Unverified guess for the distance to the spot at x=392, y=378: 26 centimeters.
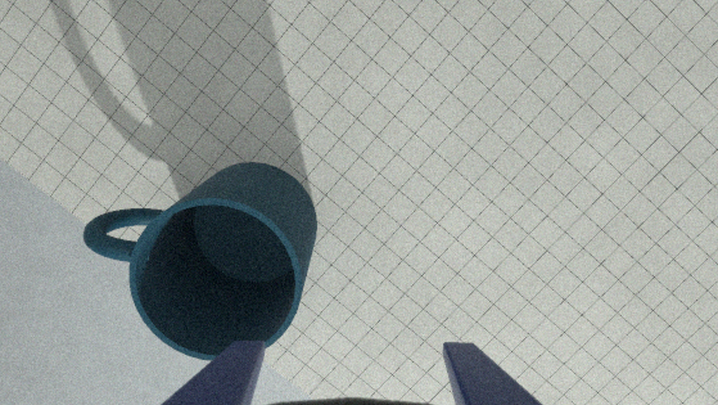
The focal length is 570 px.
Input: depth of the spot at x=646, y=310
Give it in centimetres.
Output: 35.7 centimetres
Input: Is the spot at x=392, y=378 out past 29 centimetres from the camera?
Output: Yep
